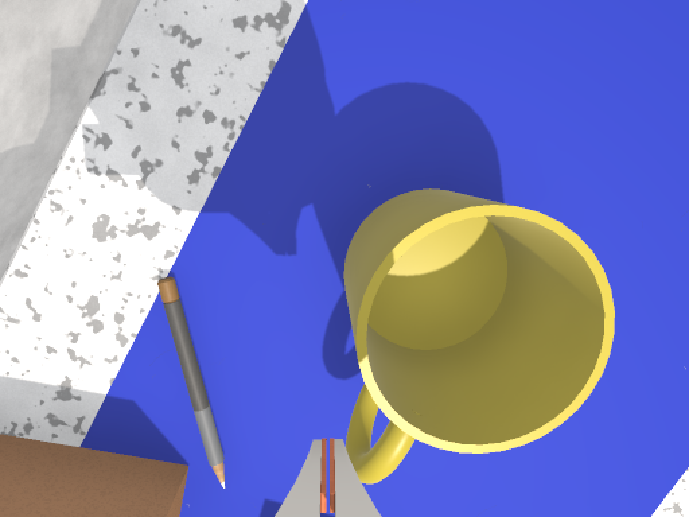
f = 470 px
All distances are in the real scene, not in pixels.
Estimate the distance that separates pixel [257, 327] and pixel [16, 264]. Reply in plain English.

Straight-line distance, pixel [257, 327] to pixel [16, 264]: 107 mm.

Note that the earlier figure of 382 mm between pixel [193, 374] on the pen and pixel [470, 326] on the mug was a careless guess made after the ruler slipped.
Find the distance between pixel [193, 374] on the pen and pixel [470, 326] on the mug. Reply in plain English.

The distance from pixel [193, 374] on the pen to pixel [470, 326] on the mug is 126 mm.

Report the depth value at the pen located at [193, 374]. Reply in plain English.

The depth of the pen located at [193, 374] is 211 mm.

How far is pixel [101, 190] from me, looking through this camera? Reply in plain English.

In camera coordinates, pixel [101, 190] has a depth of 201 mm.

